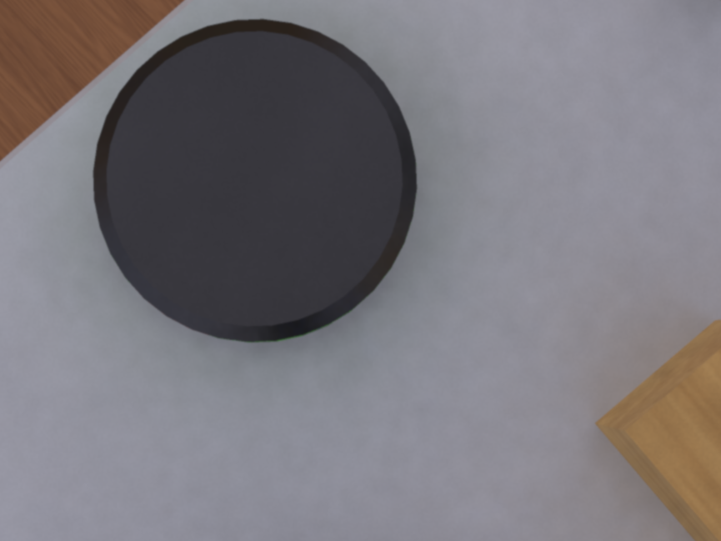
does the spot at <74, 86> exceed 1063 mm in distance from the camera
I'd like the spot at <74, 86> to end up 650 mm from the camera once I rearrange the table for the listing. Yes
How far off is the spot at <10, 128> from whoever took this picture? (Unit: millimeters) 1299 mm
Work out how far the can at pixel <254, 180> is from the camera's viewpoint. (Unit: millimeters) 461 mm
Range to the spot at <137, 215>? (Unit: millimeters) 460 mm
